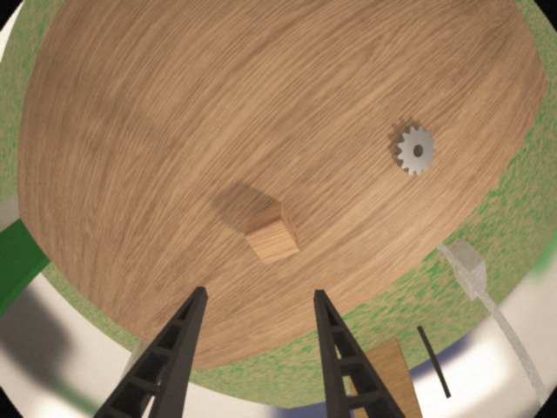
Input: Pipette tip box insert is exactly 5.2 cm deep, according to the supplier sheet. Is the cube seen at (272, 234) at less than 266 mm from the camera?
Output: Yes
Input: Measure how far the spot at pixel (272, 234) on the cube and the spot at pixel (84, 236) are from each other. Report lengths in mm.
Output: Approximately 332 mm
